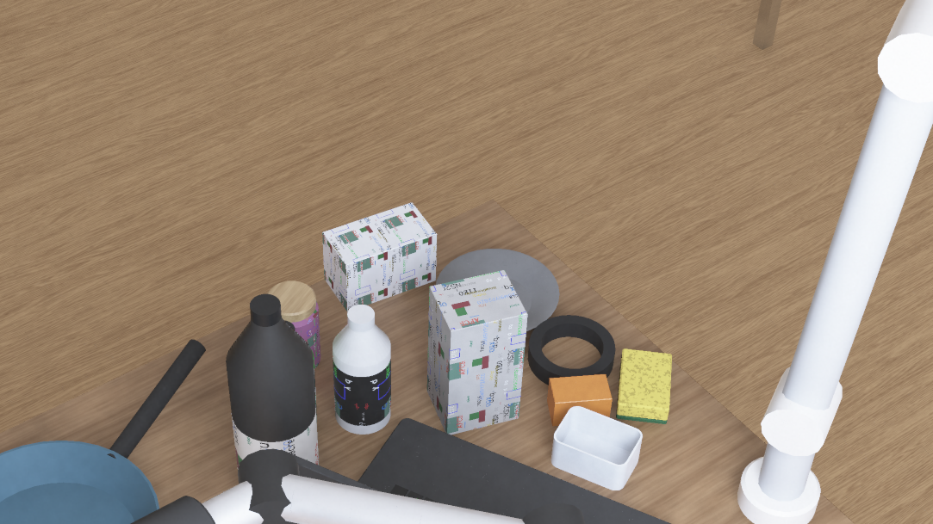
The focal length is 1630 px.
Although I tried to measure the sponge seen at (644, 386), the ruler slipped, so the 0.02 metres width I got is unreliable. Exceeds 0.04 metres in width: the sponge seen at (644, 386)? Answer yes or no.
Yes

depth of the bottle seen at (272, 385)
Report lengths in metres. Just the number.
1.62

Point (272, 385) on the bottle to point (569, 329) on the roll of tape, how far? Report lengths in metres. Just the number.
0.5

